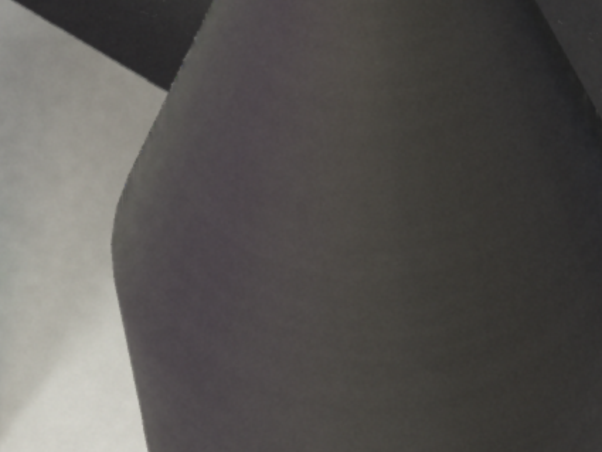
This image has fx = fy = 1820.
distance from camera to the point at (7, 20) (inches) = 22.2
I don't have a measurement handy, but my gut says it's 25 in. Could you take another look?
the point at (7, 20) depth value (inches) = 22.2
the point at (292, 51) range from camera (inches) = 8.4
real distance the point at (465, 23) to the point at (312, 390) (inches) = 2
